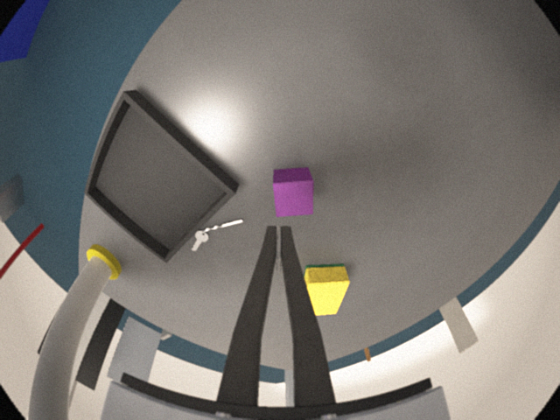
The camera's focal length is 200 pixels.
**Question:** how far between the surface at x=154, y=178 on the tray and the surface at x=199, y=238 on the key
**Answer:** 108 millimetres

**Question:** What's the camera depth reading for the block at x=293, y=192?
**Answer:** 202 millimetres

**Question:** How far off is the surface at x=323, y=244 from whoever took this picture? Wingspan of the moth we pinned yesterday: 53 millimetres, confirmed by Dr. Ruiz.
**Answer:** 293 millimetres

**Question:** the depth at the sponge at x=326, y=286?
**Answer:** 286 millimetres

